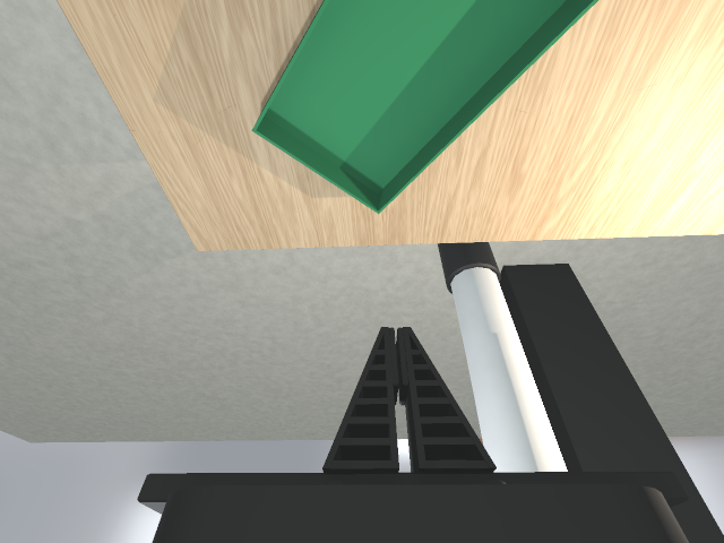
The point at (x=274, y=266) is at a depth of 190.9 cm.
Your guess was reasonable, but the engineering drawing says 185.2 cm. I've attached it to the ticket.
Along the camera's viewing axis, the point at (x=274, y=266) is 185.2 cm out.
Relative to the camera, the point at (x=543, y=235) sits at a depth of 50.8 cm.
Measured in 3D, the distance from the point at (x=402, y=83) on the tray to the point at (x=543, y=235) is 31.3 cm.
